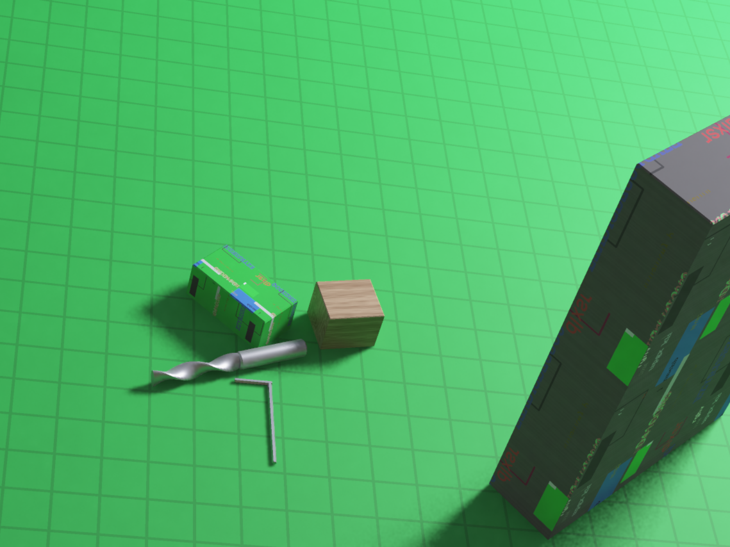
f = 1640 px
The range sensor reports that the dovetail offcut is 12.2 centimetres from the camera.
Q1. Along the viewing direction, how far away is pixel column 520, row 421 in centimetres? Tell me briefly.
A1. 102.6 centimetres, roughly.

